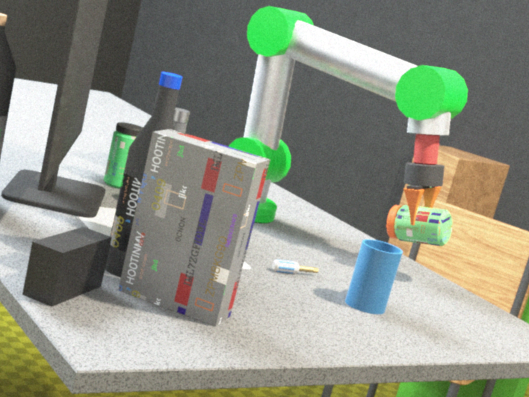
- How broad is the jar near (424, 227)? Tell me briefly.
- The true width of the jar near (424, 227) is 0.06 meters.
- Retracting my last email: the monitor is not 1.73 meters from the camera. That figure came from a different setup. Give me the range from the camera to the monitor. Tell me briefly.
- The monitor has a depth from the camera of 1.62 meters.
